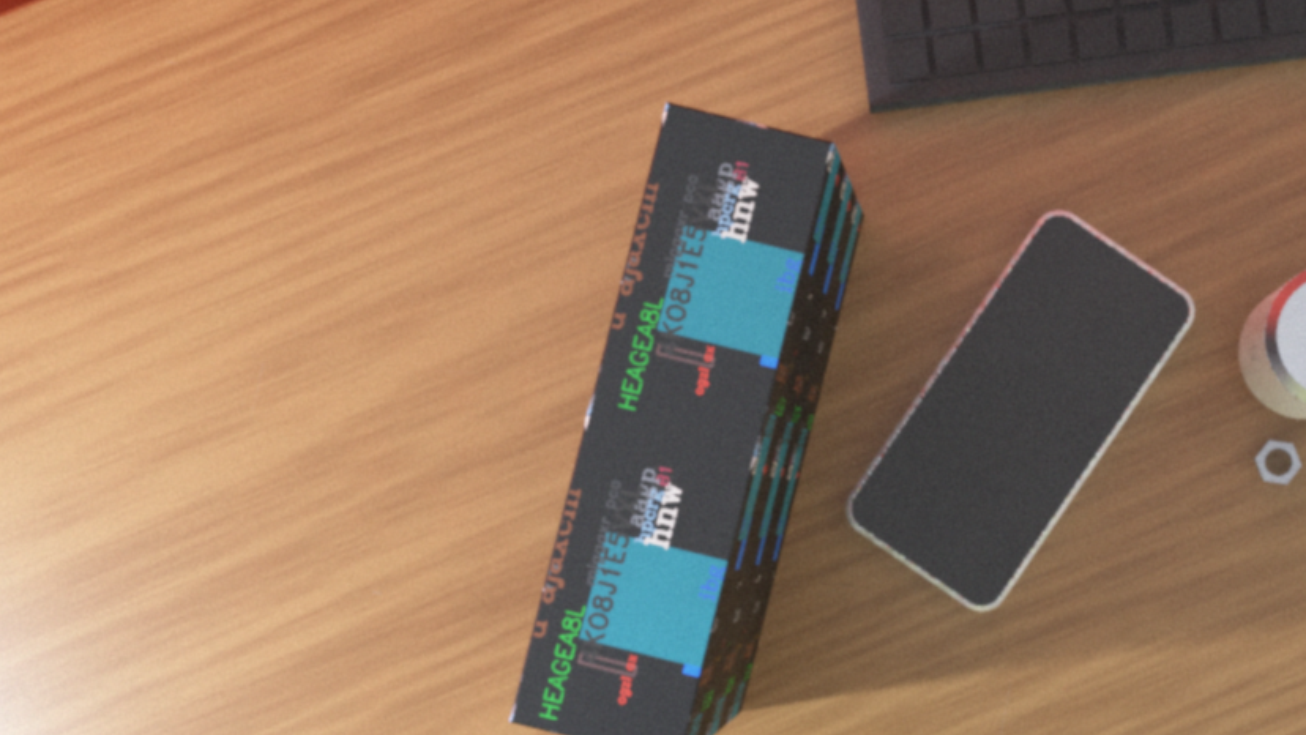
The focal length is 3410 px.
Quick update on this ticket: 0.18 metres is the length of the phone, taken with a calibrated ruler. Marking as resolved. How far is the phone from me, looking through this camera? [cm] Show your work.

Physical size = 18.0 cm (given)
Edges: (911, 568), (1128, 252)
Apparent size = √((1128 - 911)² + (568 - 252)²) = 383 px
Distance from the camera = focal length · physical size / apparent size = 3410 · 18.0 / 383 = 160.3 cm
